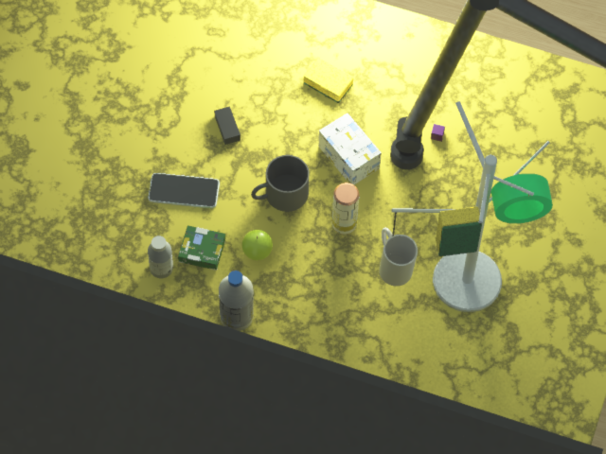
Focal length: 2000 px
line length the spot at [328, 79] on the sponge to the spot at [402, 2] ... 1.19 m
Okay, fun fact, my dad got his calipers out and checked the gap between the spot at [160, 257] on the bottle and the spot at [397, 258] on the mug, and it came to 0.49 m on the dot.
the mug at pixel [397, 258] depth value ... 4.07 m
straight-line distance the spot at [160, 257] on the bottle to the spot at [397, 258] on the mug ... 0.49 m
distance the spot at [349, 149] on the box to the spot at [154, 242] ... 0.48 m
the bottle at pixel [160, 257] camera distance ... 4.13 m
